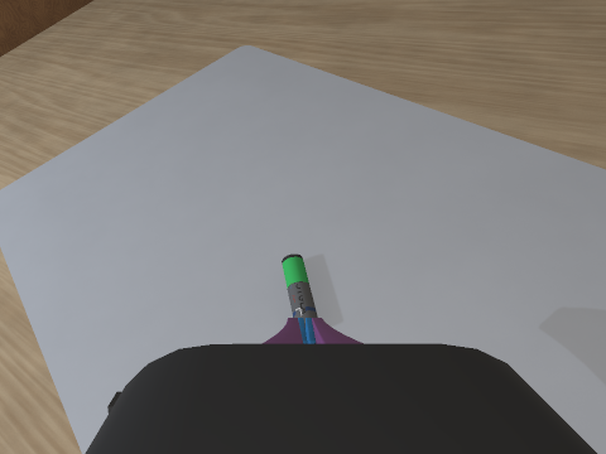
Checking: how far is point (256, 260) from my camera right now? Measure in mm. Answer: approximately 263 mm
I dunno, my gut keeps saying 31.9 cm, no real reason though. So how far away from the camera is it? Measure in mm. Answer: approximately 263 mm
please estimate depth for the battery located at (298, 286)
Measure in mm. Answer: approximately 229 mm
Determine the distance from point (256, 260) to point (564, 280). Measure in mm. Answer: approximately 184 mm
